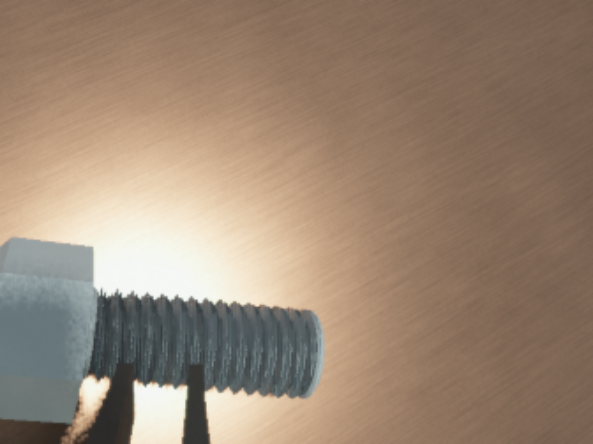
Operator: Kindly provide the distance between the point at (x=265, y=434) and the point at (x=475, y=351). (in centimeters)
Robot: 6
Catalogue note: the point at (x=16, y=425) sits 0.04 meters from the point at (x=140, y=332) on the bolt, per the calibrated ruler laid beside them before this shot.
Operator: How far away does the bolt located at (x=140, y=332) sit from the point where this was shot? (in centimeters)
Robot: 14.4
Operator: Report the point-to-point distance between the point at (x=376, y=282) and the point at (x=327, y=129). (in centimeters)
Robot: 4.3
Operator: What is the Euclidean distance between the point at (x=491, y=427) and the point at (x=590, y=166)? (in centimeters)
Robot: 8.2
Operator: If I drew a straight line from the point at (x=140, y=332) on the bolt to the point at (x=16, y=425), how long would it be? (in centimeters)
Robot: 4
